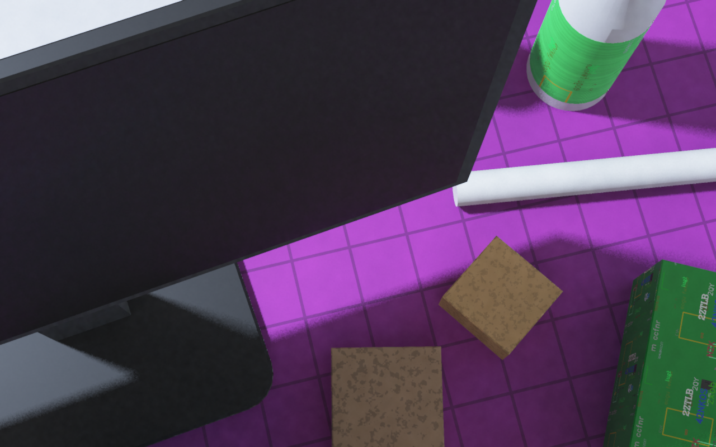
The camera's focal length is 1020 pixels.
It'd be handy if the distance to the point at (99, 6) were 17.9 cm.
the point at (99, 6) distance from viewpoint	168.4 cm
